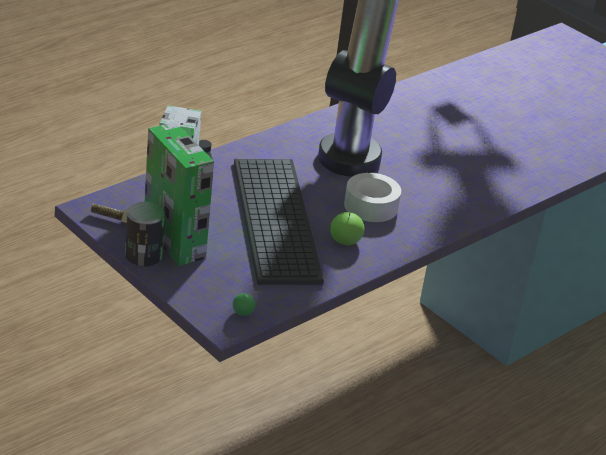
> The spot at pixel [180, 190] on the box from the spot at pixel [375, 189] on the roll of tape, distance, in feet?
1.7 ft
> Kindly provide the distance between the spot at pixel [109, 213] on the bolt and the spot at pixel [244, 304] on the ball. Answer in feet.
1.3 ft
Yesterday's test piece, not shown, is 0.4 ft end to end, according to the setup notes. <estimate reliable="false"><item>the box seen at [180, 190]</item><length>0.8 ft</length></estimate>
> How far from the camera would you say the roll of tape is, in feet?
9.8 ft
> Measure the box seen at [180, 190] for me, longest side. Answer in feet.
0.9 ft
